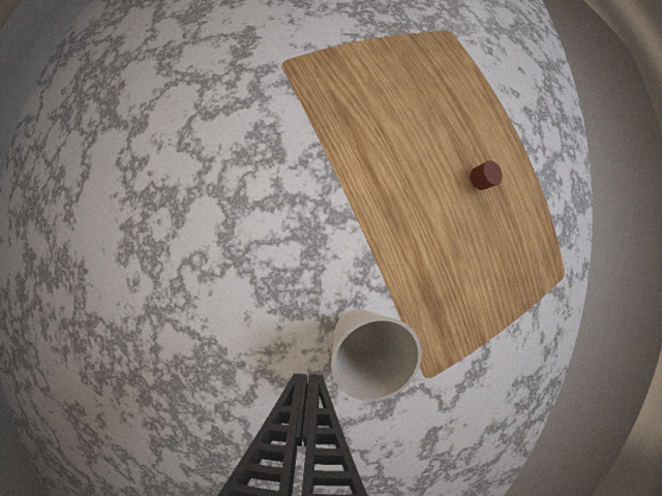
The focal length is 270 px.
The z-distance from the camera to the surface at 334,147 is 27.8 centimeters.
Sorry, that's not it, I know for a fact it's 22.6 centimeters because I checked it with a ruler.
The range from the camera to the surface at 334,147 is 22.6 centimeters.
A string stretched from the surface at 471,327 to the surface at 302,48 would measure 33.8 centimeters.
